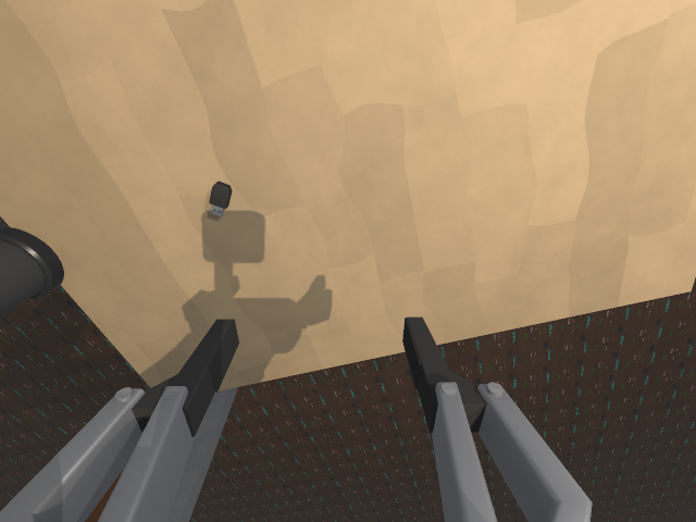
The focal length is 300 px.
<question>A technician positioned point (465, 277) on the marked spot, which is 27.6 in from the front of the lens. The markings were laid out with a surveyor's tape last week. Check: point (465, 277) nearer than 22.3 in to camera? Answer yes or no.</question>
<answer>No</answer>
